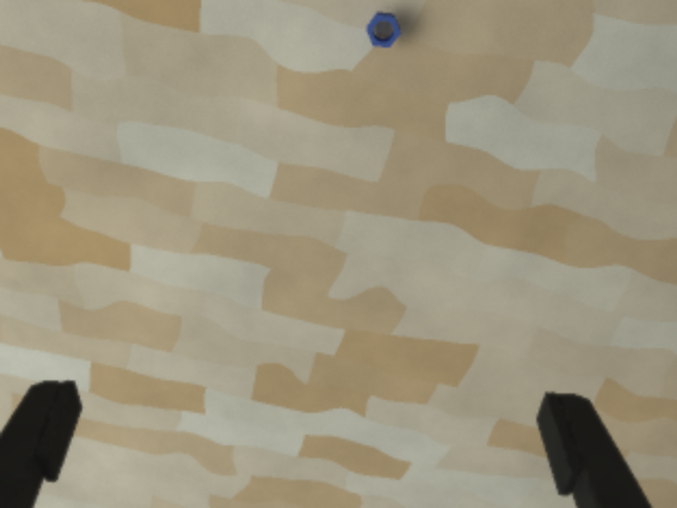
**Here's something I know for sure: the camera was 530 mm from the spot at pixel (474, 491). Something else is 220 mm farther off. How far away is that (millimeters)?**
750 mm

